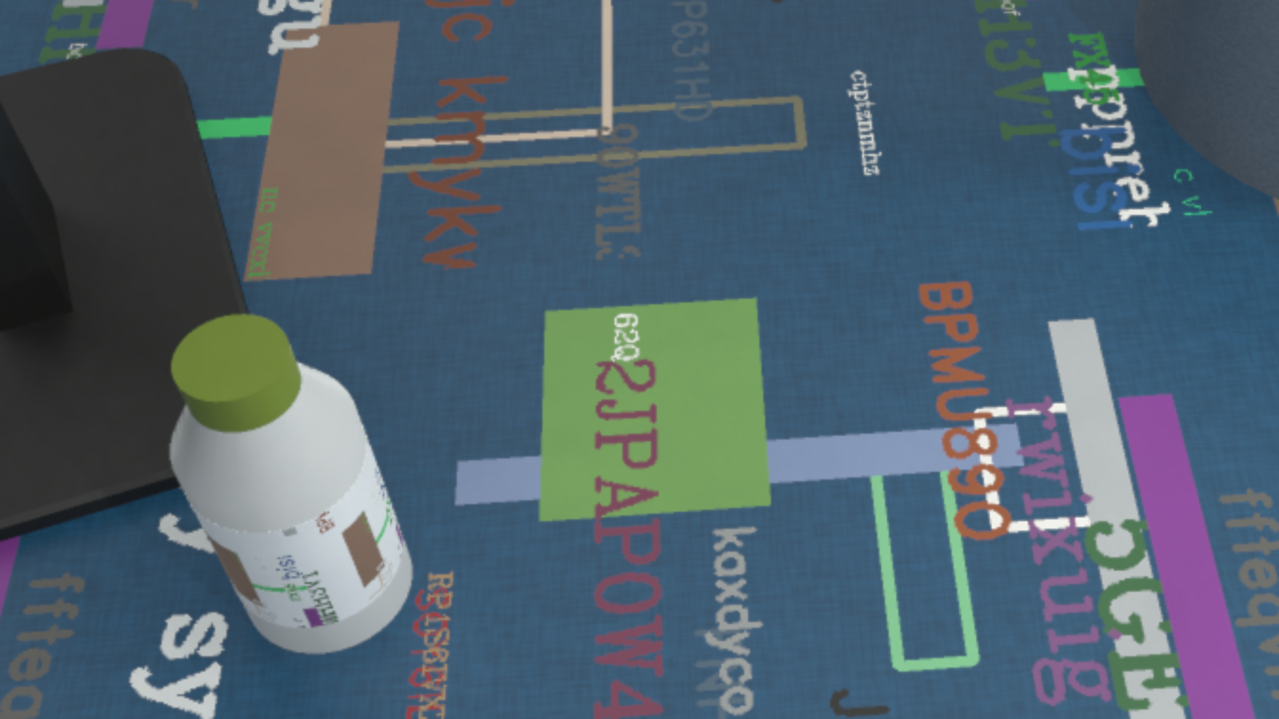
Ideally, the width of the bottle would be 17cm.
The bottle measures 4.8cm across.
